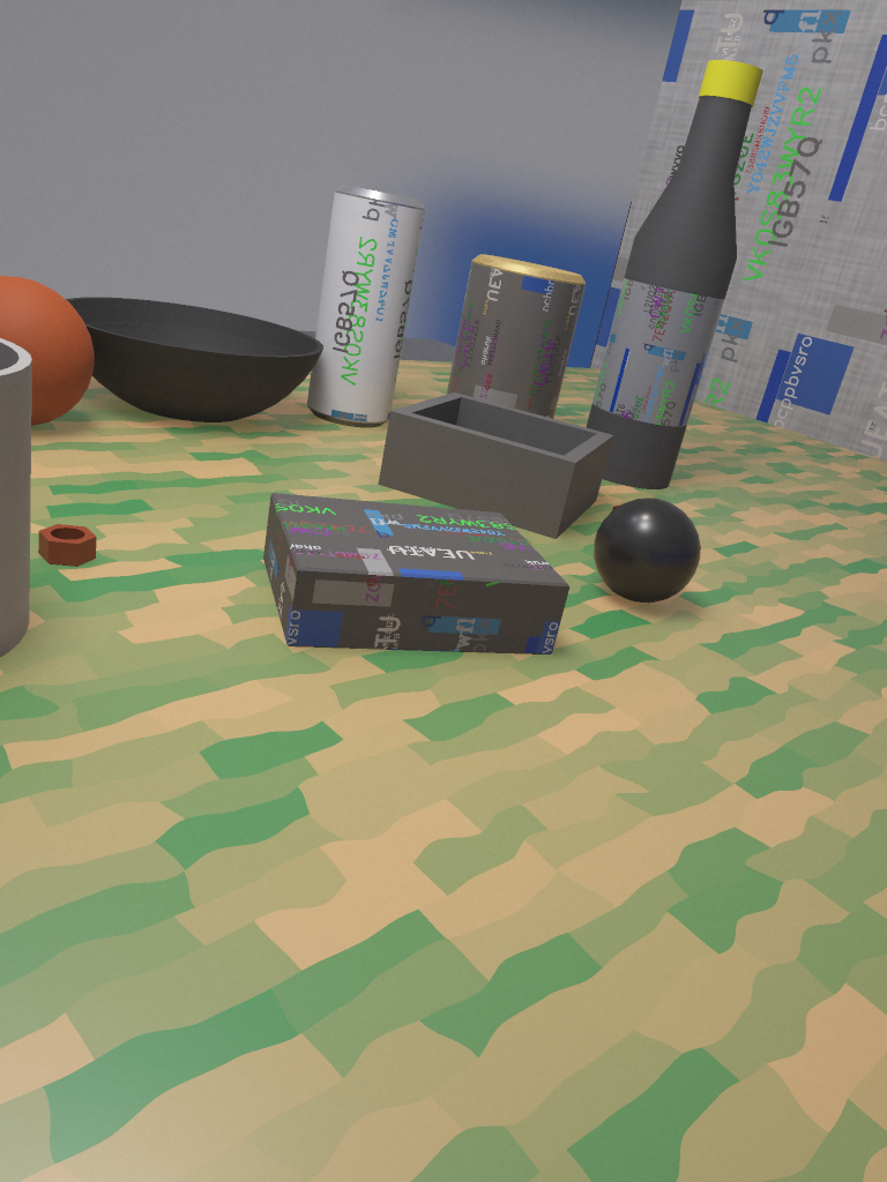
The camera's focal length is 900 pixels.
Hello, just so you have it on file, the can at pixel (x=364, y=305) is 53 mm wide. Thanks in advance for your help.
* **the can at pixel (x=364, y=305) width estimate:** 53 mm
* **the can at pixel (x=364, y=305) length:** 137 mm
